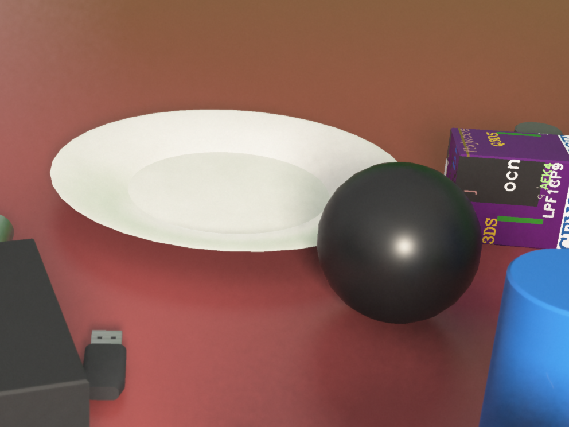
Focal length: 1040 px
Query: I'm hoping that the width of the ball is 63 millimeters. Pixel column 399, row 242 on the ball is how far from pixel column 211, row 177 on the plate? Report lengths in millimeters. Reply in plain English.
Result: The straight-line distance between pixel column 211, row 177 on the plate and pixel column 399, row 242 on the ball is 177 millimeters.
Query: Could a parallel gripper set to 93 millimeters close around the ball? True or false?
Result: True.
